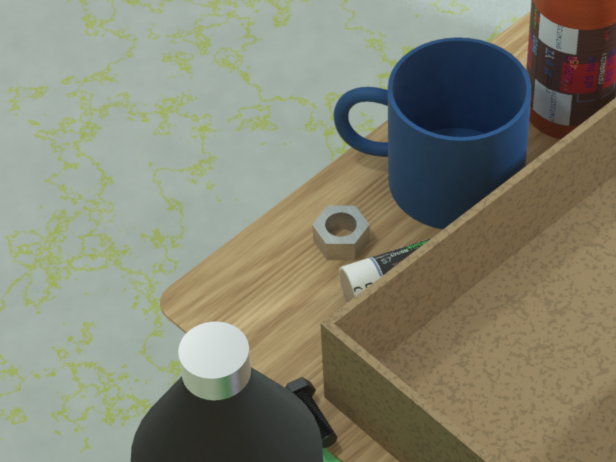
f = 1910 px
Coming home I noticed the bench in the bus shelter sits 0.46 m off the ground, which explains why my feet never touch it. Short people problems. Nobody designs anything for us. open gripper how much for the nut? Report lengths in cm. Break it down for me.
Distance: about 123.2 cm
Endpoints: (313, 232), (369, 232)
Size in pixels = 369 - 313 = 56 px
Actual size = distance * size in pixels / focal length = 123.2 * 56 / 1910 = 3.6 cm
